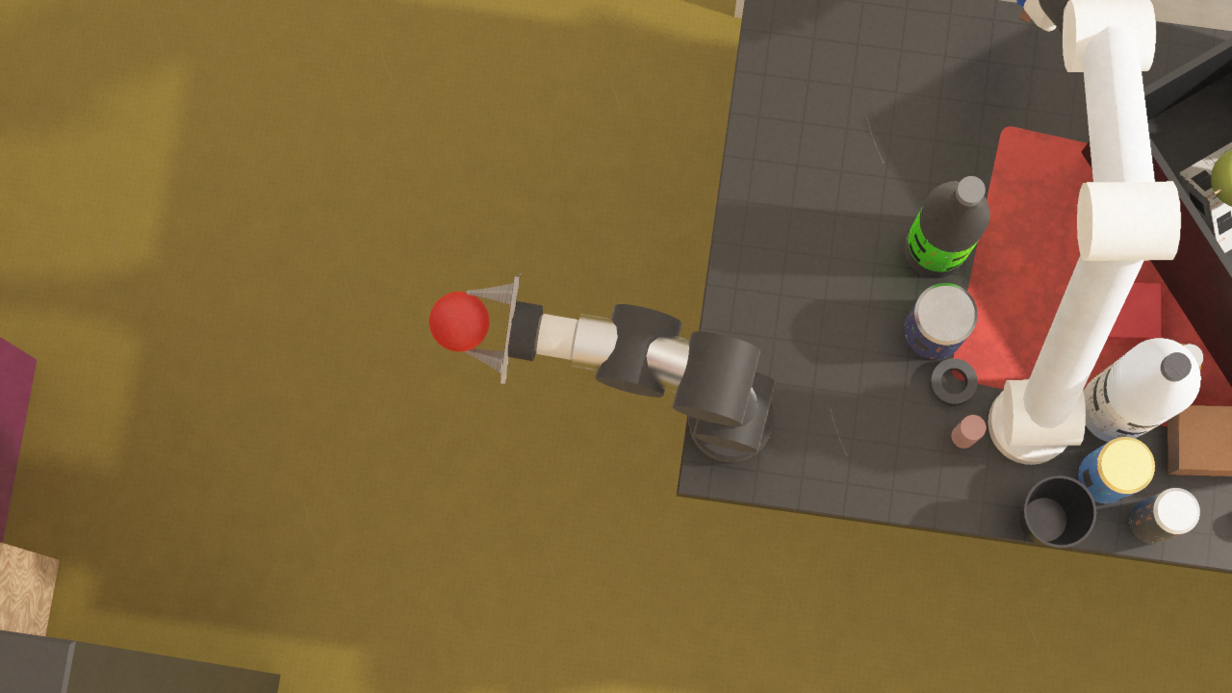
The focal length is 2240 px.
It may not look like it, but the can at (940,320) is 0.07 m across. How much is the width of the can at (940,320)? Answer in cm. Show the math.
Actual span = 7.0 cm (your figure)
There's nothing to calculate: the width is 7.0 cm.
